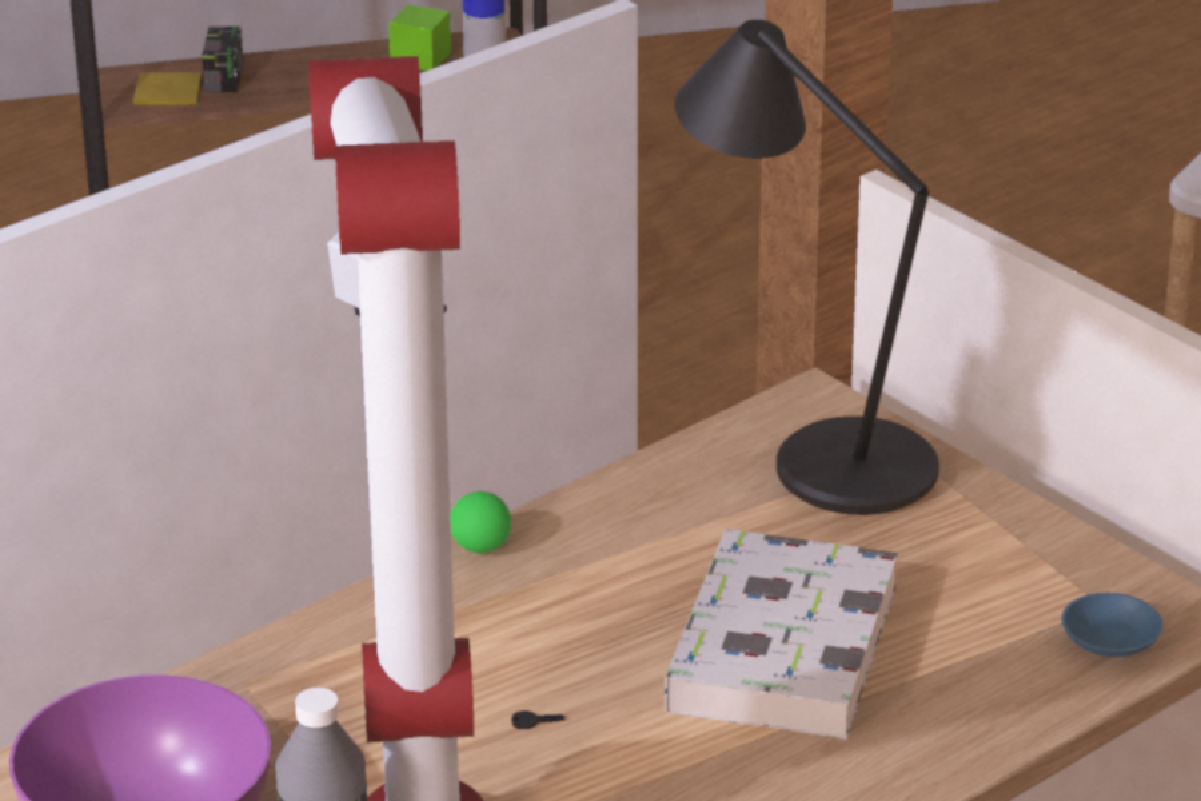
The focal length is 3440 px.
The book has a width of 0.5 ft.
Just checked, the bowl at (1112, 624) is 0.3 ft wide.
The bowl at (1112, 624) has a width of 0.3 ft.
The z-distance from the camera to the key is 10 ft.
